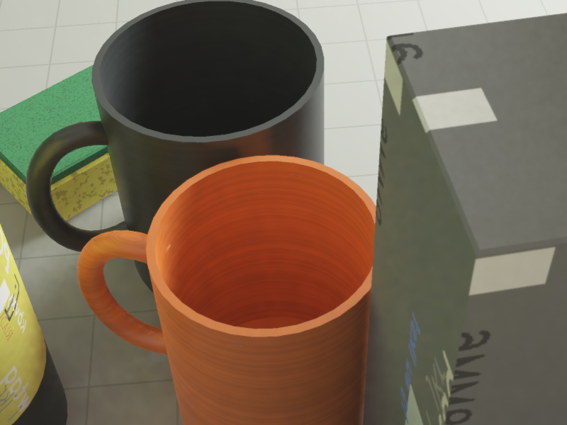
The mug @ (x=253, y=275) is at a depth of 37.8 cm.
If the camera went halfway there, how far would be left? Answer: 18.9 cm
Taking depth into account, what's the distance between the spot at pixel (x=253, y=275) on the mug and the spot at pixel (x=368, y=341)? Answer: 8.2 cm
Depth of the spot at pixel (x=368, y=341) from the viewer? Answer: 30.9 cm
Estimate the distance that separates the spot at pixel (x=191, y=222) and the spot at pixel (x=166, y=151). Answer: 2.8 cm
